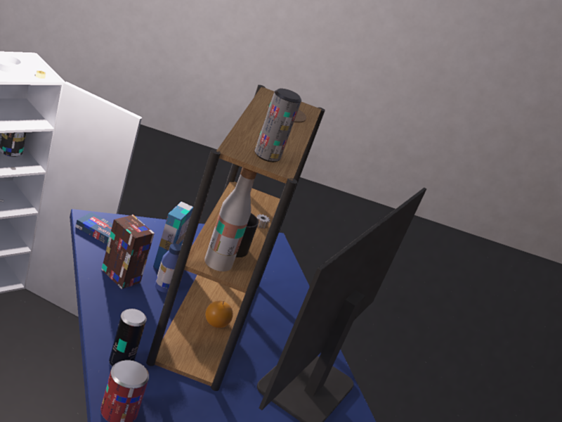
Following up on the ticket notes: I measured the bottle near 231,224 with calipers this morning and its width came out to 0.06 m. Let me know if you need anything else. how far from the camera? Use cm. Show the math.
Physical size = 6.0 cm (as stated)
Endpoints: (219, 215), (246, 224)
Apparent size = sqrt((246 - 219)^2 + (224 - 215)^2) = 28 px
Focal length: about 730 px
Depth = focal length * physical size / apparent size = 730 * 6.0 / 28 = 156.4 cm
